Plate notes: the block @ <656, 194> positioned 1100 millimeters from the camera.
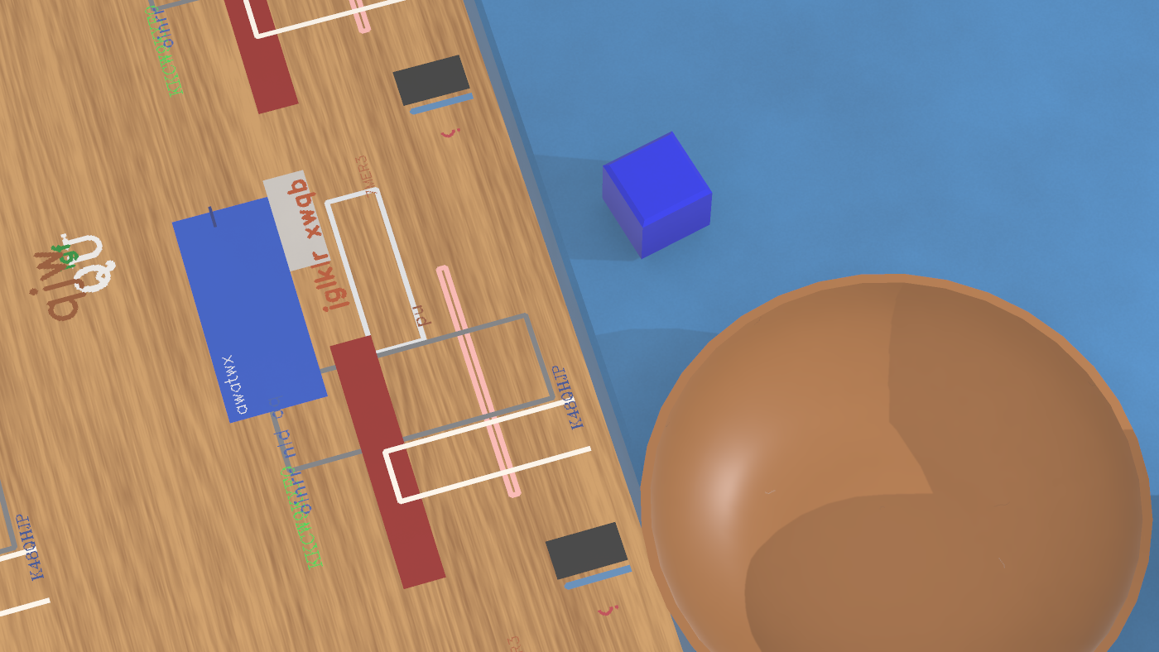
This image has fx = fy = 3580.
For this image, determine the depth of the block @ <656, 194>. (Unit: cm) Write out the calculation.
Distance from the camera ≈ 110.0 cm, as given
There's nothing to calculate: the depth is 110.0 cm.
